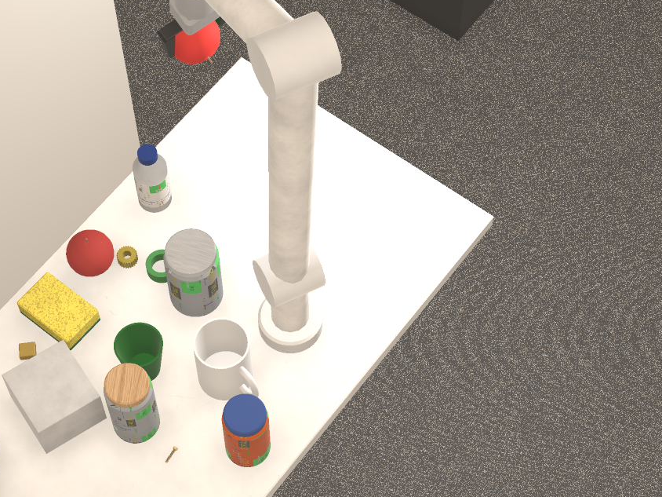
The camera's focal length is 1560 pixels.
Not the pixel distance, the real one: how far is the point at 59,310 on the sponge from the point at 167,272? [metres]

approx. 0.19 m

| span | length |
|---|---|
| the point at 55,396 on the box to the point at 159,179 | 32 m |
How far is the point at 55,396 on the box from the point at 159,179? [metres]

About 0.38 m, going by the photo. Is 32 m a typo?

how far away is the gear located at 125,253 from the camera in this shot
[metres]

approx. 2.38 m

